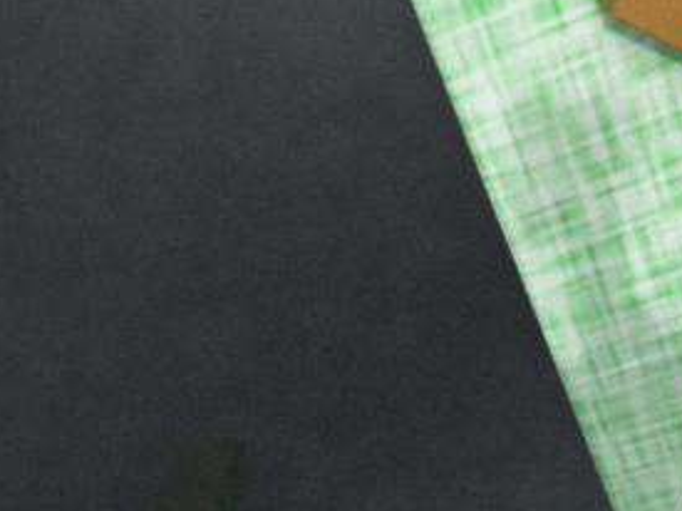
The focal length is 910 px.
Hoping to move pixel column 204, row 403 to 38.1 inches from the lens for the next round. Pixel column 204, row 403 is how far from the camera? Roughly 50 inches from the viewpoint.
